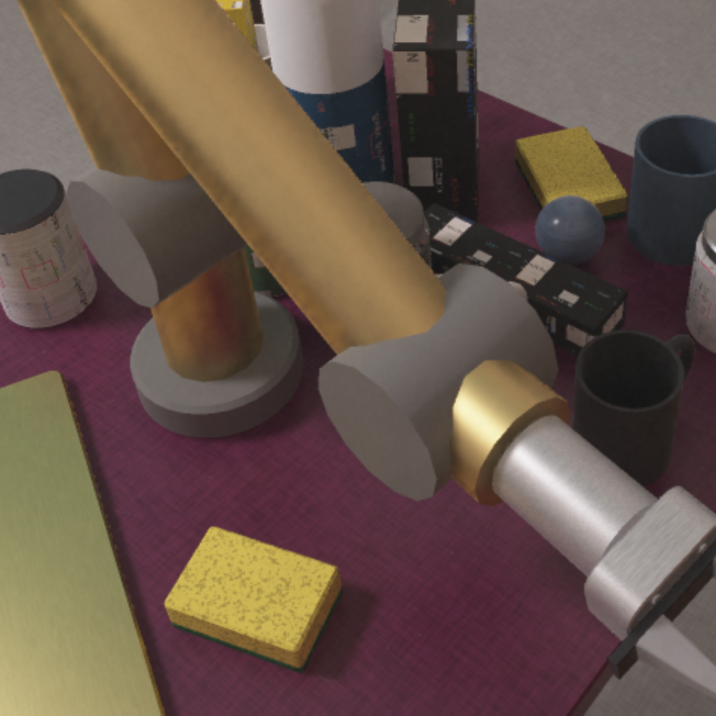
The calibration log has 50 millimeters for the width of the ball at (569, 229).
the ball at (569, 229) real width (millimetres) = 50
